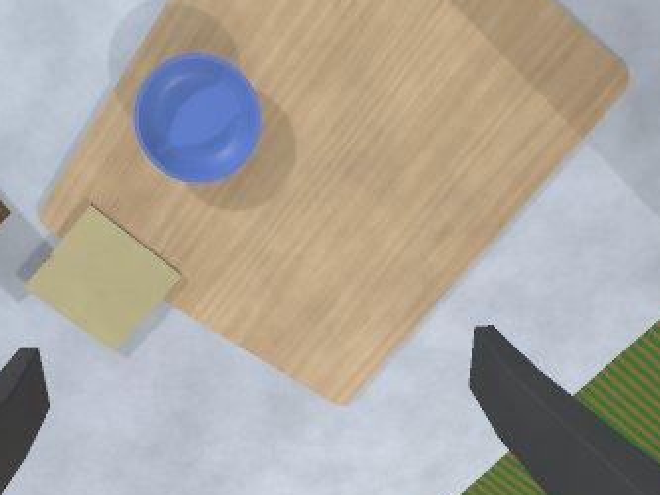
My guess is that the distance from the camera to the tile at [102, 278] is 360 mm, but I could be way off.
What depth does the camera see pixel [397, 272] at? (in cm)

49.8 cm

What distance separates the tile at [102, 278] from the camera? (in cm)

45.9 cm

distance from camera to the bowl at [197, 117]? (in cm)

43.4 cm

